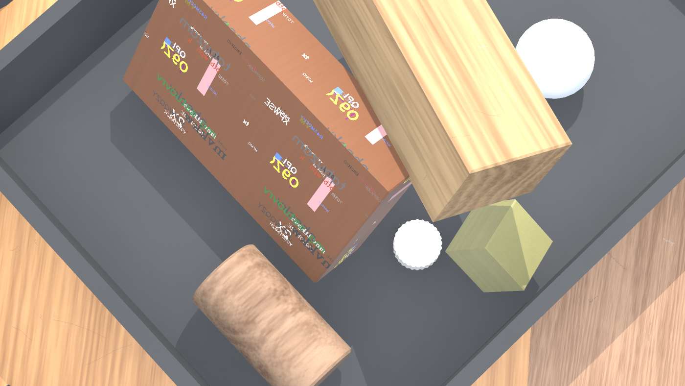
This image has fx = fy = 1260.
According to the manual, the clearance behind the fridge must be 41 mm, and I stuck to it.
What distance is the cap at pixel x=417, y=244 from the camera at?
715 mm
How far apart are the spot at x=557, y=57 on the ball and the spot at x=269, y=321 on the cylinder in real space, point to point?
217 mm
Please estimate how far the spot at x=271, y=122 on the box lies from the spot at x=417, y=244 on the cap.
117 mm
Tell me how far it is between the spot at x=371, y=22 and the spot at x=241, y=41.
67 mm
